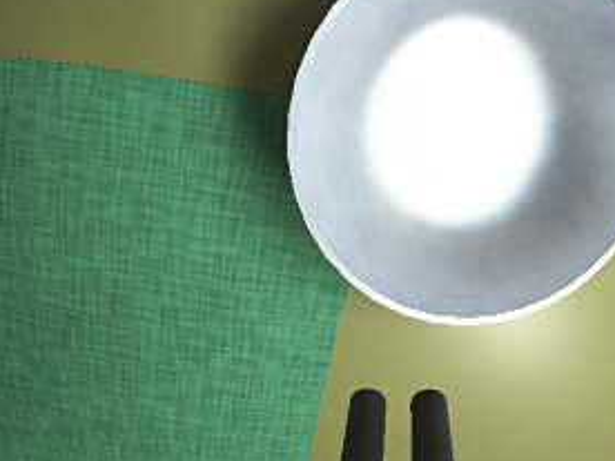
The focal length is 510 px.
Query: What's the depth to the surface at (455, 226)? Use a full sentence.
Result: The range from the camera to the surface at (455, 226) is 239mm.
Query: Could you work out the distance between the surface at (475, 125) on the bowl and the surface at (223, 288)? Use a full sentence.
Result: The Euclidean distance from the surface at (475, 125) on the bowl to the surface at (223, 288) measures 146mm.
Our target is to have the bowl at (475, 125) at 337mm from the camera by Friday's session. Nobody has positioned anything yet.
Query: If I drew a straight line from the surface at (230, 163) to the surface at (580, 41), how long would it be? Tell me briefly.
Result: The surface at (230, 163) and the surface at (580, 41) are 168mm apart.
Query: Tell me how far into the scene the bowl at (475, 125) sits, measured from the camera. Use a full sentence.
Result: The distance between the lens and the bowl at (475, 125) is 227mm.
